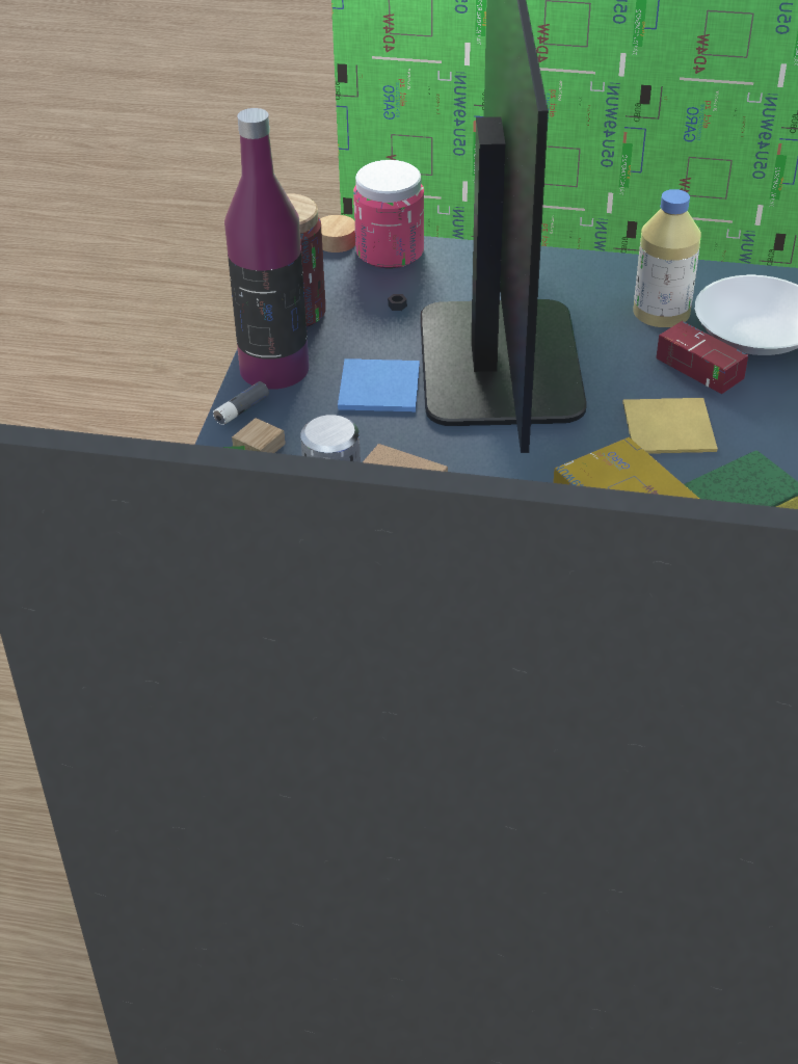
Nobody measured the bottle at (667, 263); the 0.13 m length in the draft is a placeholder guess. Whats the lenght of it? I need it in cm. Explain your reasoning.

Depth ~ 168.5 cm
Endpoints: (660, 327), (676, 189)
Size in the image = sqrt((676 - 660)**2 + (327 - 189)**2) = 139 px
Focal length ~ 1530 px
Actual size = depth * size in the image / focal length = 168.5 * 139 / 1530 = 15.3 cm
